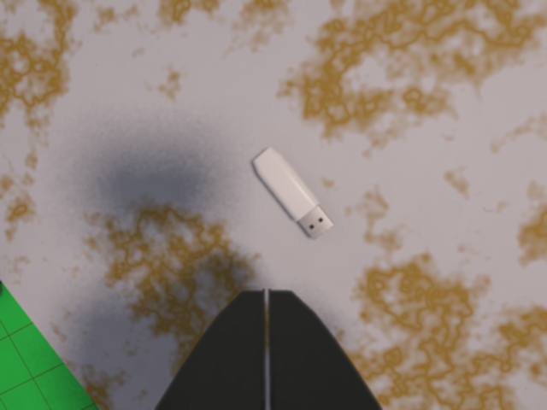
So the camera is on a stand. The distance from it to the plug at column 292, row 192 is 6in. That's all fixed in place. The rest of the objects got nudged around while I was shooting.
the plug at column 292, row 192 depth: 6in
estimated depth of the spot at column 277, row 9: 6in
